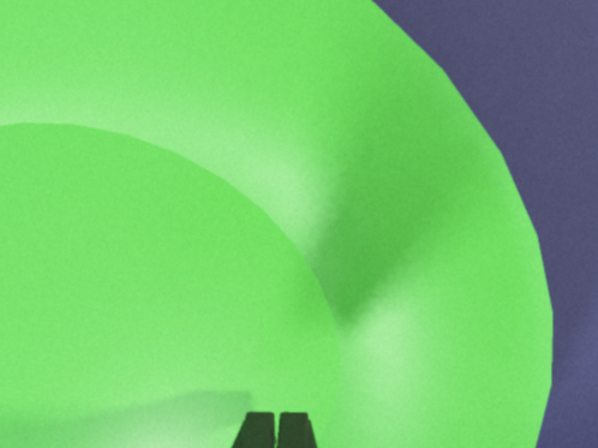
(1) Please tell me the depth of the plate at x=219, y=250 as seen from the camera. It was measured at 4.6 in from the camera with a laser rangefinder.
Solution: Based on your figure, 4.6 in.
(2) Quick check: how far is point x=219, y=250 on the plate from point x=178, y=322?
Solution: 0.8 in
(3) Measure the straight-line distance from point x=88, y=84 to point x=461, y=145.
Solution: Straight line: 2.4 in.
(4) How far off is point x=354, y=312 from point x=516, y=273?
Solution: Straight line: 1.3 in.
